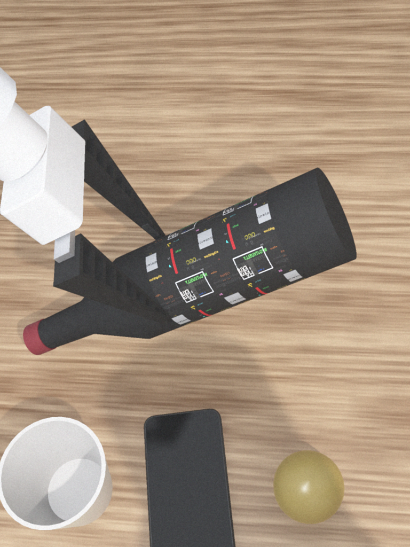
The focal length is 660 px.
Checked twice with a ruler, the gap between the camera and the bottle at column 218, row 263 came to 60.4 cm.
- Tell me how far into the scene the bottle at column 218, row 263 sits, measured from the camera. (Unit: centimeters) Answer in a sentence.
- The depth is 60.4 cm.
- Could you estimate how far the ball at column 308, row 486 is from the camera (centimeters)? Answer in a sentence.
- It's 60.9 cm away.
